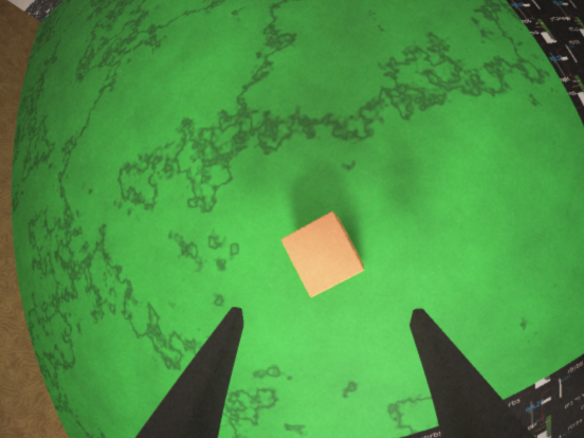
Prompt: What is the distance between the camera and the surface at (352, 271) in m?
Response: 0.19 m

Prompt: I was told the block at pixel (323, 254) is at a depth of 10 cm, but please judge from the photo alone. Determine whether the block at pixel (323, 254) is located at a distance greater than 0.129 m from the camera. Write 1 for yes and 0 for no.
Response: 1

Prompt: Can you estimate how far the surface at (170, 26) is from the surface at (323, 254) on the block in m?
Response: 0.363 m

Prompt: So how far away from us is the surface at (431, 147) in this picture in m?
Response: 0.234 m

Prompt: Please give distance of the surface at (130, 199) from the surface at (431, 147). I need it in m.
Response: 0.316 m

